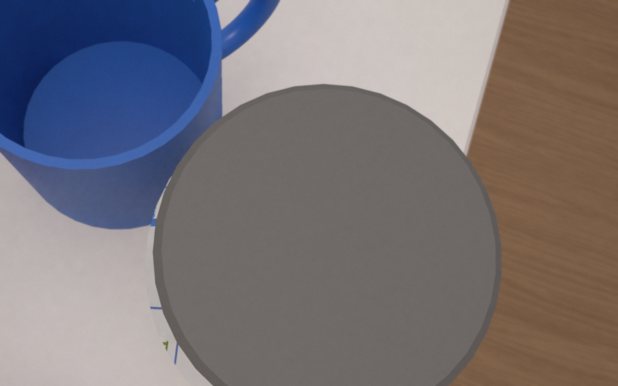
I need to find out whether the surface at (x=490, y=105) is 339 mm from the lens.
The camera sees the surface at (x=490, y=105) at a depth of 1149 mm.
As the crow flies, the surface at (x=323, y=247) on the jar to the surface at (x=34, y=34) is 171 mm.
